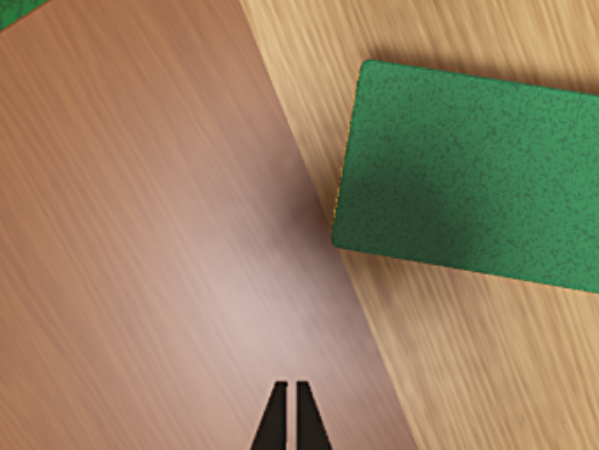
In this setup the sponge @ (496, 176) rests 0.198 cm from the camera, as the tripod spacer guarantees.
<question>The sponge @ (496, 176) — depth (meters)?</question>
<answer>I think there's been a mix-up: it looks like 0.198 m, not 0.198 cm.</answer>
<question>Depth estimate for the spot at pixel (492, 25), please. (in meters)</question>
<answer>Roughly 0.22 m</answer>
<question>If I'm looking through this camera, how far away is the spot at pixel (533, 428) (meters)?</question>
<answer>Roughly 0.247 m</answer>
